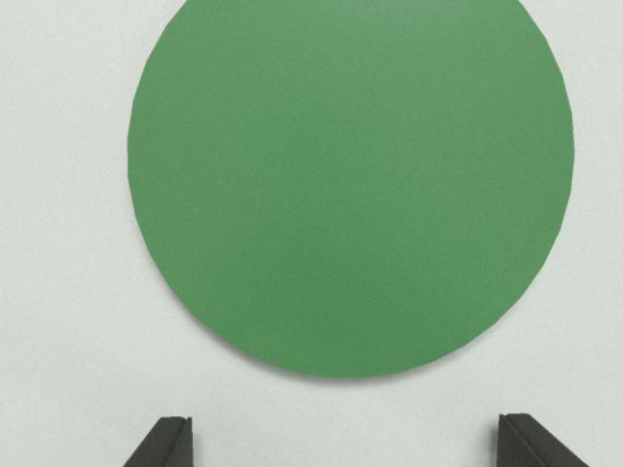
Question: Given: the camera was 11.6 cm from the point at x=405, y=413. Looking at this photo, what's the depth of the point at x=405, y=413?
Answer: 11.6 cm

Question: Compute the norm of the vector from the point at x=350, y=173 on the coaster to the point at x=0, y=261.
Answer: 7.8 cm

